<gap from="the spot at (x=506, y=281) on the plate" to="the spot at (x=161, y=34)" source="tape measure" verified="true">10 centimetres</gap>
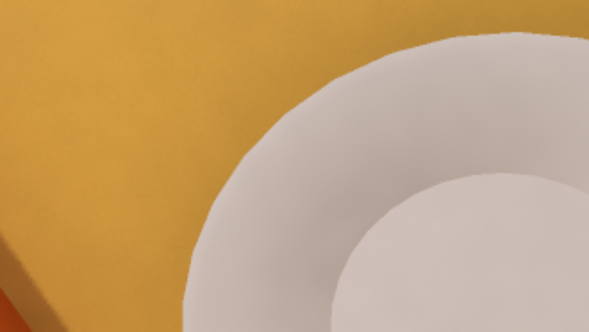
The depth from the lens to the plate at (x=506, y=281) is 16 centimetres.
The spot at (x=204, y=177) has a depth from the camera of 18 centimetres.
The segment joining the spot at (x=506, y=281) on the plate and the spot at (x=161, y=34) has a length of 10 centimetres.
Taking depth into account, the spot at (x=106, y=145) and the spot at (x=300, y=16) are 6 centimetres apart.
